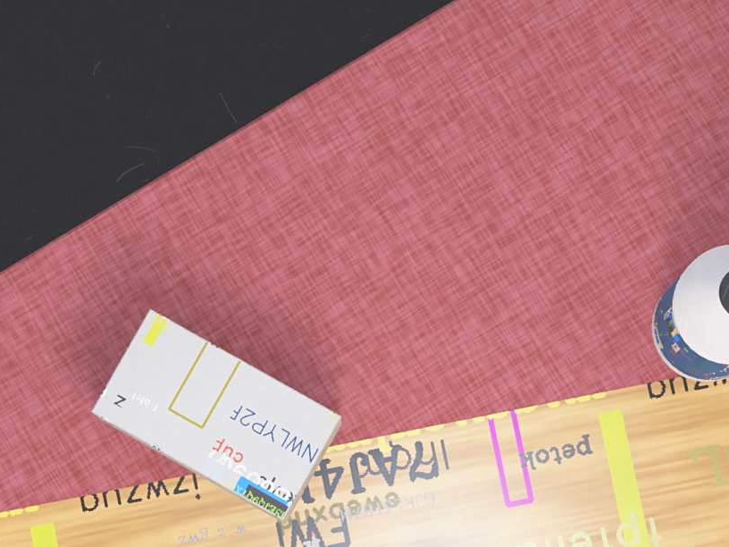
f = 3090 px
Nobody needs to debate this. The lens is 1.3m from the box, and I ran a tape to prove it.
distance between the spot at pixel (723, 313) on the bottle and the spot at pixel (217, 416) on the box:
0.2m
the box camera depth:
1.3m
